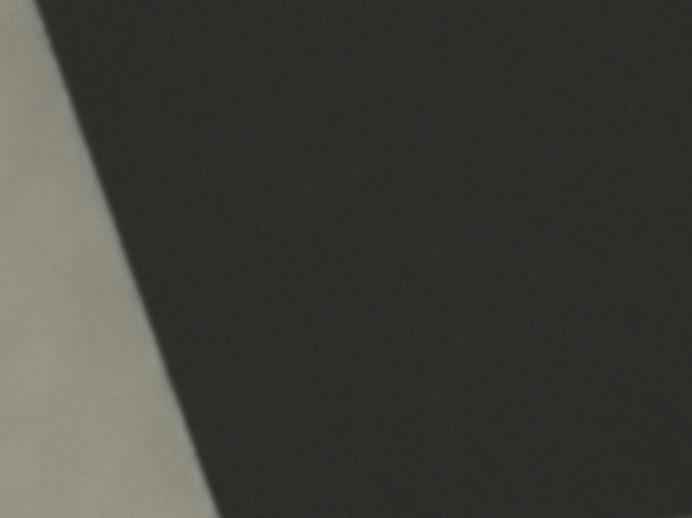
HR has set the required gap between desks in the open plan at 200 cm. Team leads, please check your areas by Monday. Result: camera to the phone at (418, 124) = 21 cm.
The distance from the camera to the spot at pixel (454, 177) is 21 cm.
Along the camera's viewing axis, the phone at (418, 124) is 21 cm out.
